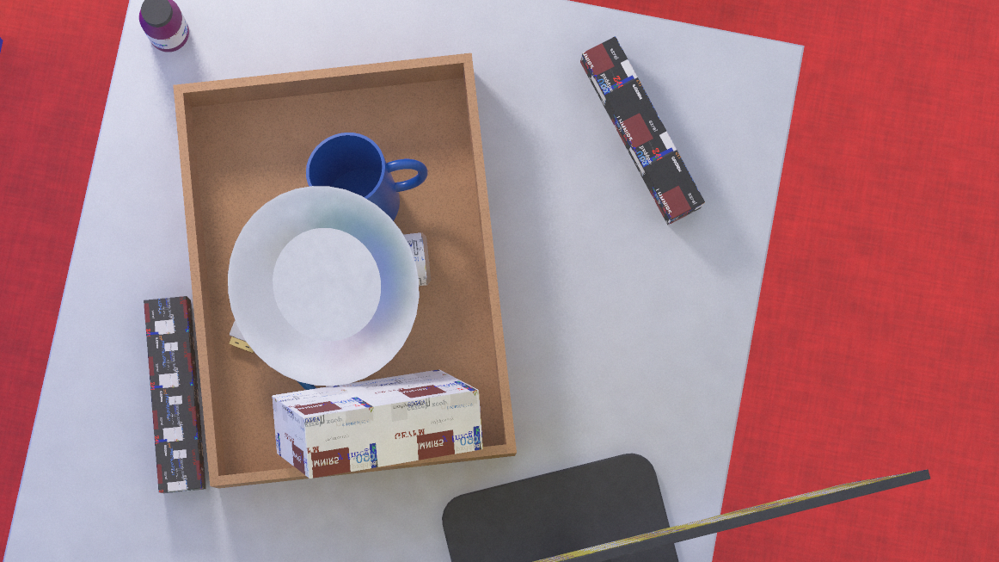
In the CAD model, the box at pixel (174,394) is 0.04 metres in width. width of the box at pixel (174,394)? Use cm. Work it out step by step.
Real size = 4.0 cm (given)
Answer: 4.0 cm
